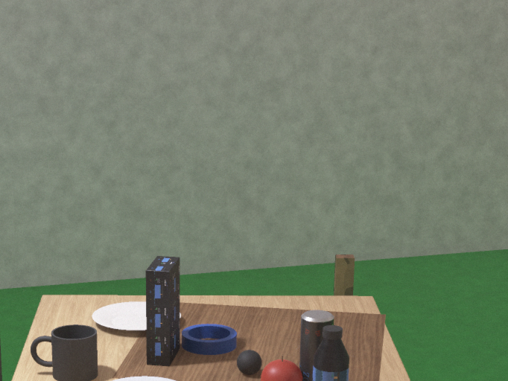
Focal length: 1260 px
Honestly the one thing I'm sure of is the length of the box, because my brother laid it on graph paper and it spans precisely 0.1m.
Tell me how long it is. 0.1m
